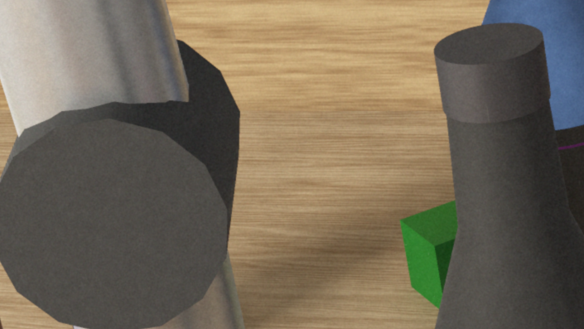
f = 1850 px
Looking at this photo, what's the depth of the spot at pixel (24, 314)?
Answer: 92.1 cm.
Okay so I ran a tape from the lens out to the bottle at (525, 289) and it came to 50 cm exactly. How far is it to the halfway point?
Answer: 25 cm.
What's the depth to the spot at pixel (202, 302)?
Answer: 64.9 cm.
